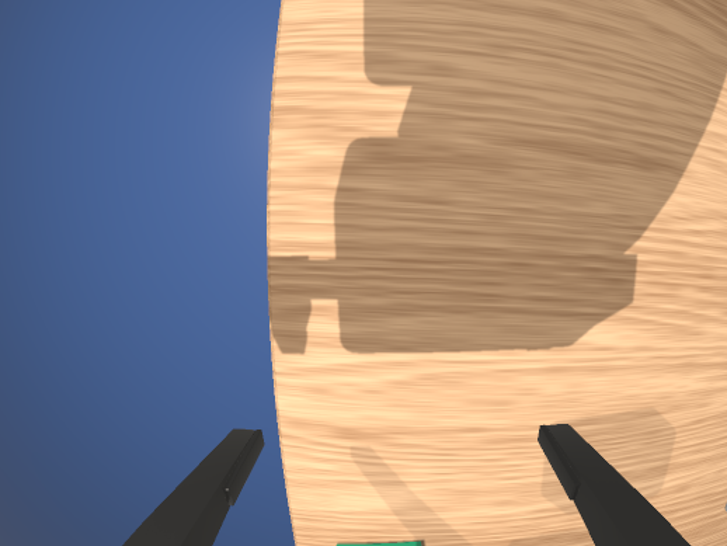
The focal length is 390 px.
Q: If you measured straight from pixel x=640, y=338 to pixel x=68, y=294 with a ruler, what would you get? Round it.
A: 162 centimeters
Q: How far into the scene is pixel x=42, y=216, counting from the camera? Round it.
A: 115 centimeters
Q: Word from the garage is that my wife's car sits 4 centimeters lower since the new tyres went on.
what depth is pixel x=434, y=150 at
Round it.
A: 13 centimeters
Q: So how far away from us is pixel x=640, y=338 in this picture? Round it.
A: 14 centimeters
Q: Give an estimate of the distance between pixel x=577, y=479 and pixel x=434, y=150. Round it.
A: 11 centimeters
